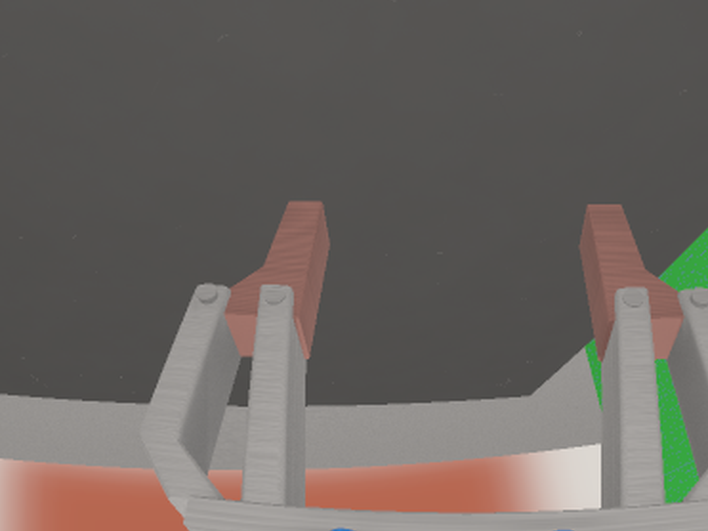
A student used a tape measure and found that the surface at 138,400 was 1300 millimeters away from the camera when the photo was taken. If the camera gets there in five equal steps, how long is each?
260 millimeters.
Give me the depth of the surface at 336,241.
839 millimeters.
